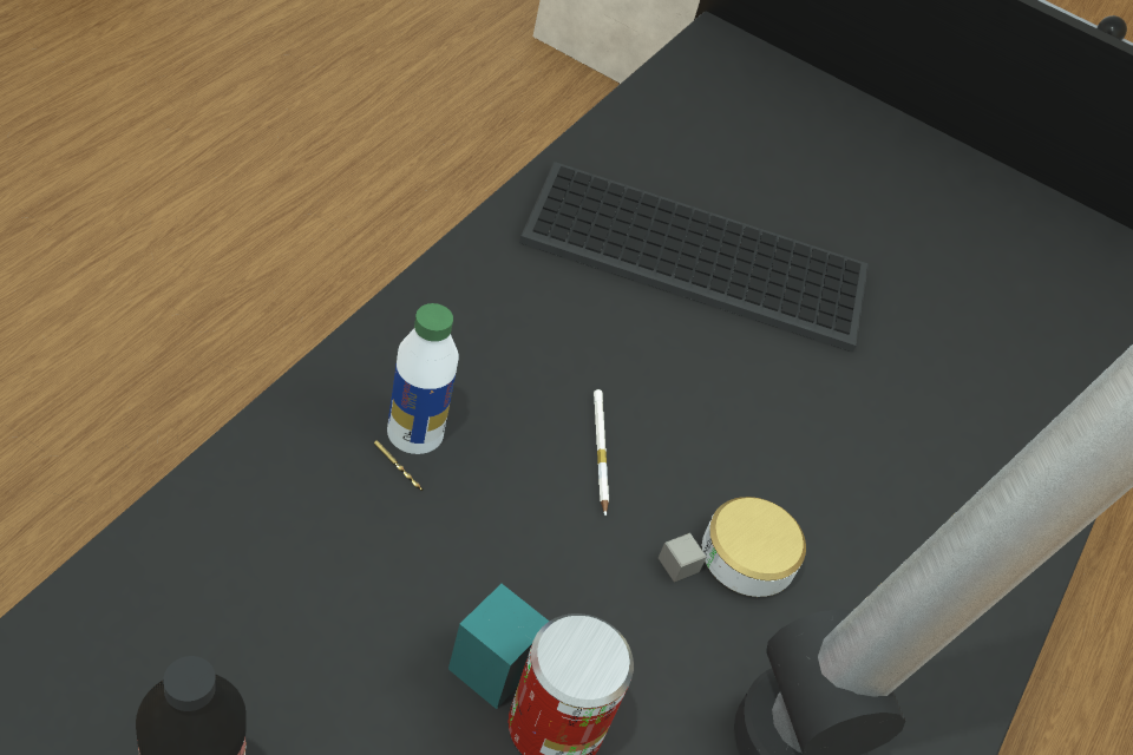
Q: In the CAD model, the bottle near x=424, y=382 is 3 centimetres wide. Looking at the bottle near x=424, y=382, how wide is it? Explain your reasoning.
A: Actual size = 3.0 cm (your figure)
Answer: 3.0 cm
